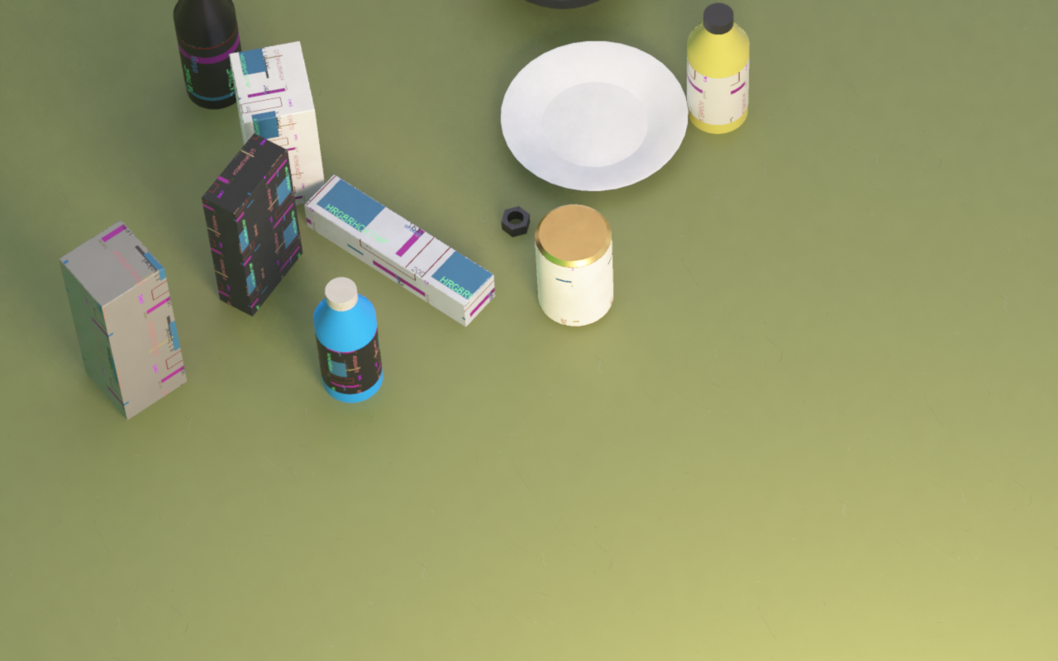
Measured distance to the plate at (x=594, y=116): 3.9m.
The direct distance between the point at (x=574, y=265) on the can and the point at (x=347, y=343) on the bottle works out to 0.23m.
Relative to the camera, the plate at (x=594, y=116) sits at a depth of 3.9m.
